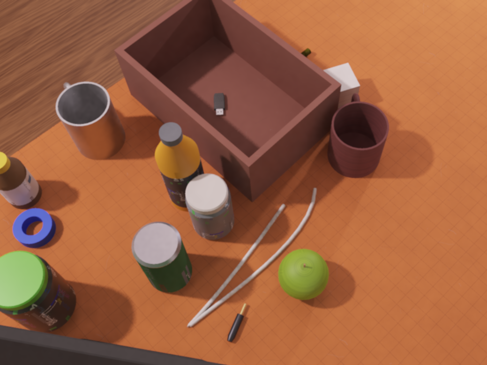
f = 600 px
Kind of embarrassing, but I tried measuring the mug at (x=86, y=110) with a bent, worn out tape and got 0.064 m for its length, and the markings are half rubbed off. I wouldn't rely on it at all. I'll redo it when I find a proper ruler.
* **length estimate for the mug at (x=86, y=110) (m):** 0.128
